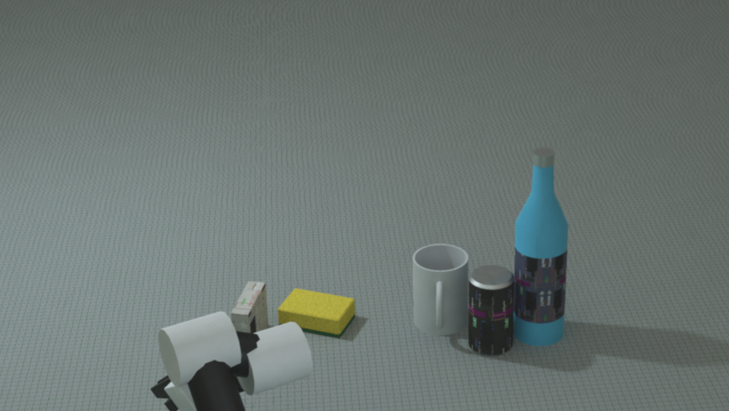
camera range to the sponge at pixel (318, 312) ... 2.1 m
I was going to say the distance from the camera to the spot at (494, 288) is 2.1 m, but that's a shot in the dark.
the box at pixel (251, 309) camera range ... 2 m
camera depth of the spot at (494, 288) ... 2 m
